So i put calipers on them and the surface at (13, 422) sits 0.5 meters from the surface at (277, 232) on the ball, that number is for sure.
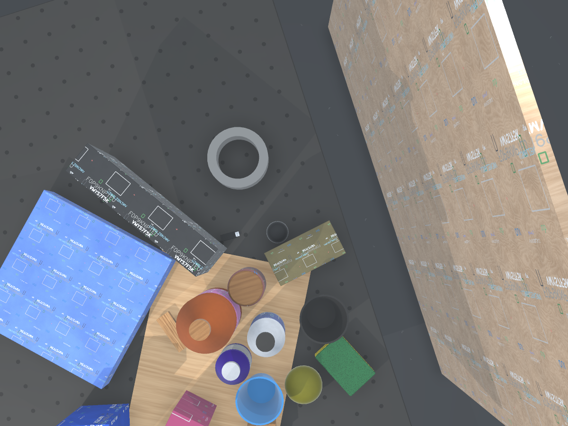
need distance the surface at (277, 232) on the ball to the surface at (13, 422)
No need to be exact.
0.5 meters

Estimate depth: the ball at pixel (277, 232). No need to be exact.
Approximately 1.2 meters

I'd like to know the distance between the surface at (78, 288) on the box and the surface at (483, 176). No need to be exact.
Approximately 0.6 meters

